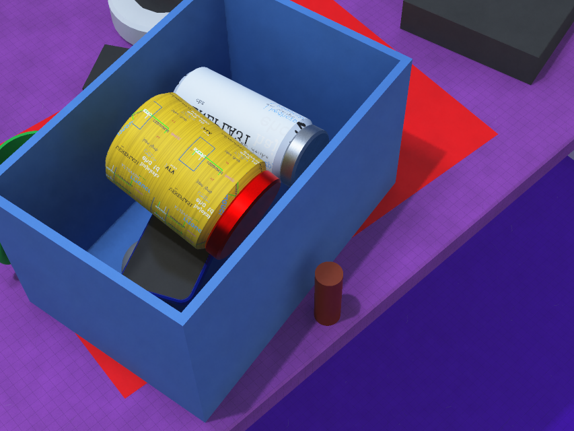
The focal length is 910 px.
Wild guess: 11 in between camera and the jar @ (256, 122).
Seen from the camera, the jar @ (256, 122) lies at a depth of 29.9 in.
